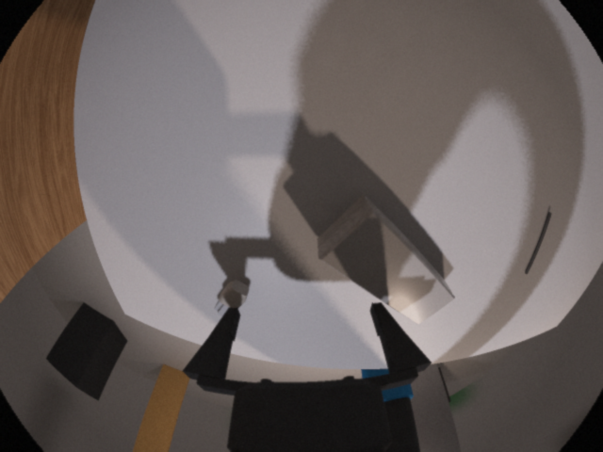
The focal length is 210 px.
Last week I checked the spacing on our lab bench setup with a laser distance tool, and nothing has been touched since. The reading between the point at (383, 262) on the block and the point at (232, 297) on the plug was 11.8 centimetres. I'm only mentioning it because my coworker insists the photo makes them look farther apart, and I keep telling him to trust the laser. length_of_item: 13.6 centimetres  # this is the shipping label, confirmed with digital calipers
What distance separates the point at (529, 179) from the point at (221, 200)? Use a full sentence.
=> In the real scene, the point at (529, 179) and the point at (221, 200) are separated by 26.3 centimetres, point to point.
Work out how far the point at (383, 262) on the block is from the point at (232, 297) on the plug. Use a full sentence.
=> From the point at (383, 262) on the block to the point at (232, 297) on the plug it is 11.8 centimetres.
